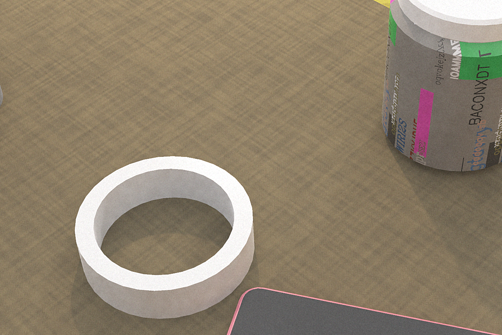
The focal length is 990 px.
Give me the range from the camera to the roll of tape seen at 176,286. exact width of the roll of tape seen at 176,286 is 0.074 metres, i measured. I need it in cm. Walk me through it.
Real size ≈ 7.4 cm (your figure)
Endpoints: (76, 243), (253, 232)
Apparent size = sqrt((253 - 76)^2 + (243 - 232)^2) = 177 px
Depth = focal length * real size / apparent size = 990 * 7.4 / 177 = 41.4 cm
